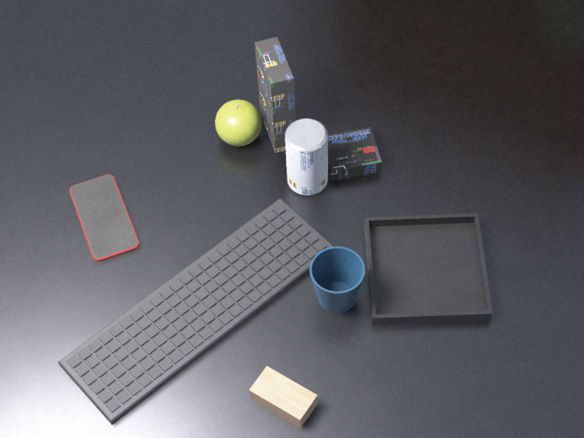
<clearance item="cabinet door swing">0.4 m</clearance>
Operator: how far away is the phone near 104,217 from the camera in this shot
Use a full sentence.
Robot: Relative to the camera, the phone near 104,217 sits at a depth of 1.81 m.
